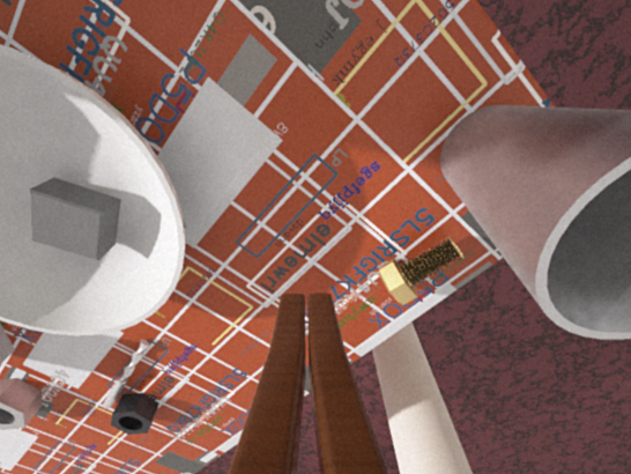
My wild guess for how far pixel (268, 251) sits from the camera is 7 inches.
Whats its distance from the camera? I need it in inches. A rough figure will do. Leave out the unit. 8
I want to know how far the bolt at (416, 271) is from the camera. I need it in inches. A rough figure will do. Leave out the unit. 7
